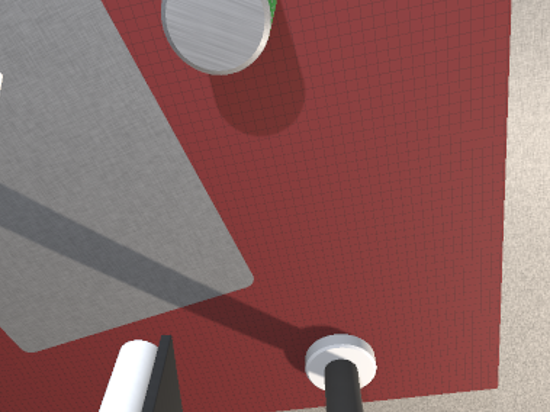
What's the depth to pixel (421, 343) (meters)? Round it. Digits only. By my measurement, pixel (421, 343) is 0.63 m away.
0.63
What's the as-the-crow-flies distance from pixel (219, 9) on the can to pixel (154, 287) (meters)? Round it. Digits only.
0.36
